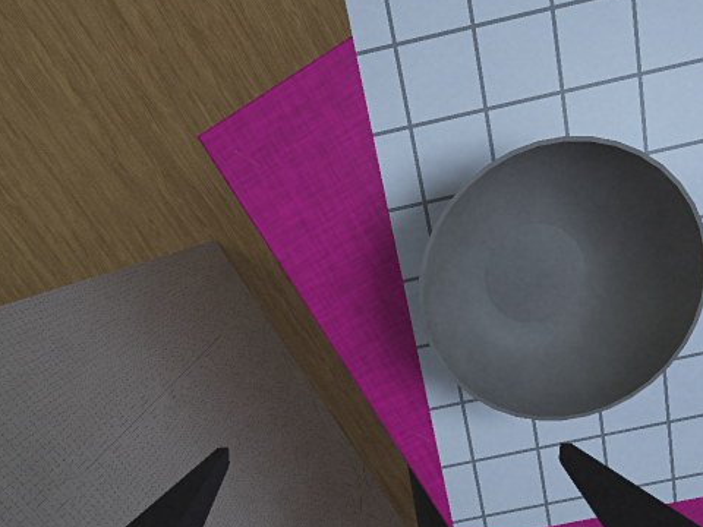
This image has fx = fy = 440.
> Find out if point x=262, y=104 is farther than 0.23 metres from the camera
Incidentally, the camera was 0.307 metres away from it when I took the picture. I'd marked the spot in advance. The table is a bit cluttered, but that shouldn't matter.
Yes.
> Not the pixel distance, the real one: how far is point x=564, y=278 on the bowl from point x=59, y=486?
0.521 metres.
